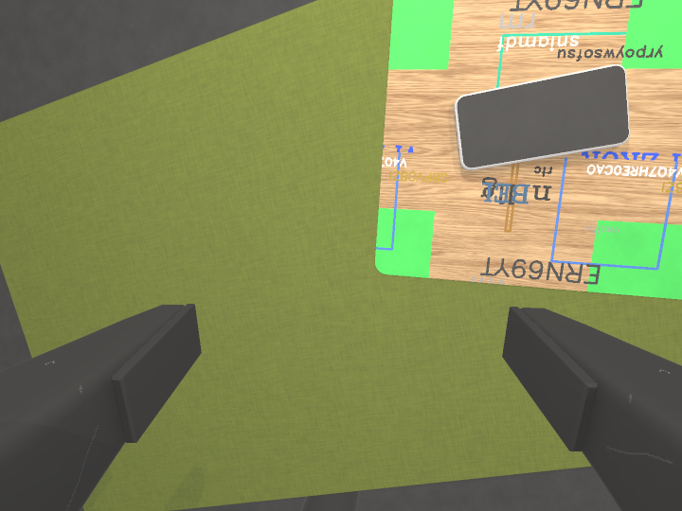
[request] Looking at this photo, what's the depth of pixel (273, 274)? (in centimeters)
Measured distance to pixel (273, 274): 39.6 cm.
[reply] 39.6
